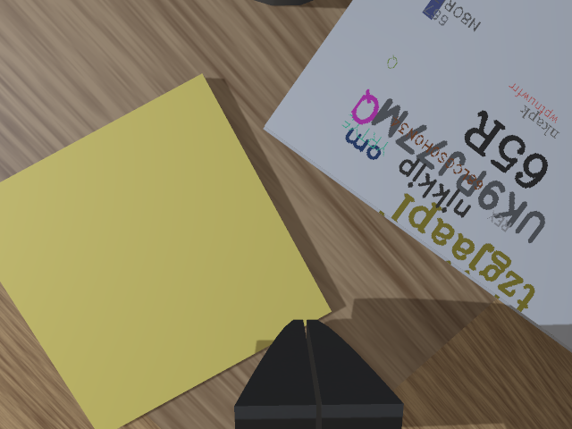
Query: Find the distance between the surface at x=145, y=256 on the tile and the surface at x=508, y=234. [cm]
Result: 11.5 cm
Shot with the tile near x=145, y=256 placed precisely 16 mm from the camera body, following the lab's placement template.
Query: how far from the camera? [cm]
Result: Roughly 16 cm. The 16 mm figure must have the wrong number or unit.
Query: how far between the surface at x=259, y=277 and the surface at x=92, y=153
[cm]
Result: 6.5 cm
